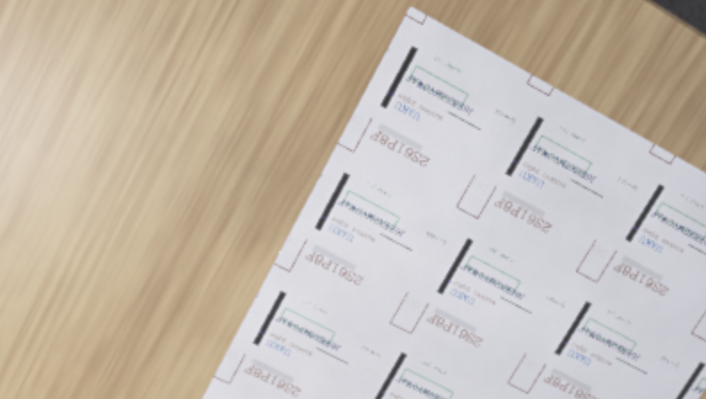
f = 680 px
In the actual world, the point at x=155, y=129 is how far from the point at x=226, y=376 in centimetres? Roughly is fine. about 12 cm
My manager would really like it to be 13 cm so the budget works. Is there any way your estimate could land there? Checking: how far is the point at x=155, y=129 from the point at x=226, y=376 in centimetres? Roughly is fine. about 12 cm
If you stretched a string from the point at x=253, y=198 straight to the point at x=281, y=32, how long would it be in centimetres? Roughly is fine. about 8 cm
